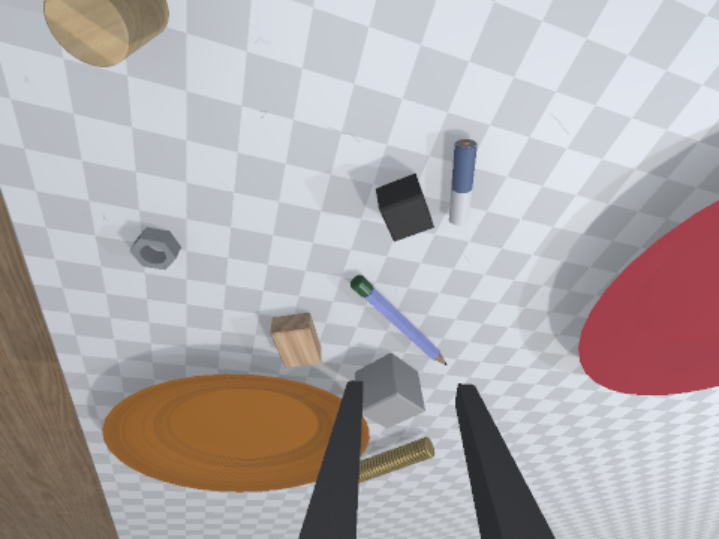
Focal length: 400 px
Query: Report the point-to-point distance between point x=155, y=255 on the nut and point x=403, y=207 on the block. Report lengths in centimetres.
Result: 13.7 centimetres
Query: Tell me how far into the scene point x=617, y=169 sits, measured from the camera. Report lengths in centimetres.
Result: 20.2 centimetres
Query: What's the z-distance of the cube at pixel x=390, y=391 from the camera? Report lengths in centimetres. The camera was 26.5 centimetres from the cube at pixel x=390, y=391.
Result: 26.5 centimetres
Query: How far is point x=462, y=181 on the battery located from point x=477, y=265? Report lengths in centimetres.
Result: 6.7 centimetres
